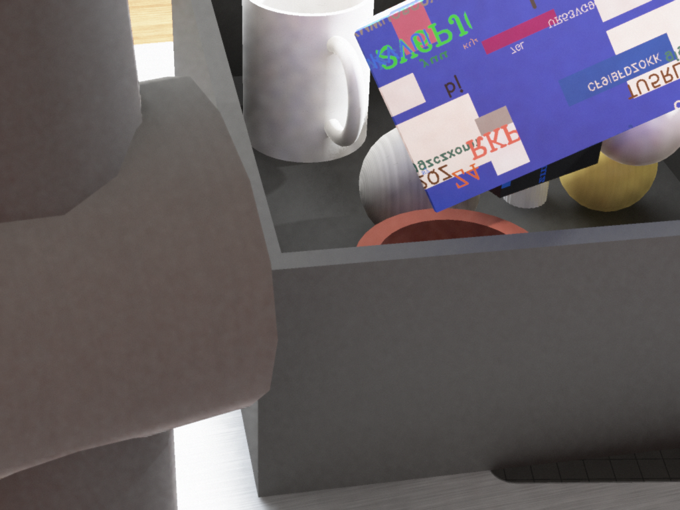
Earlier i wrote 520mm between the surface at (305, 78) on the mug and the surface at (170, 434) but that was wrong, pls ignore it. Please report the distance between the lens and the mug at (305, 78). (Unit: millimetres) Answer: 743mm
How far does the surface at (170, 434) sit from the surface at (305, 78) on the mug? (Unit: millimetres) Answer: 385mm
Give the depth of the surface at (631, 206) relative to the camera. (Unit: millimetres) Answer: 748mm
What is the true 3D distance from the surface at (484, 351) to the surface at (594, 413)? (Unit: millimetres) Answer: 69mm
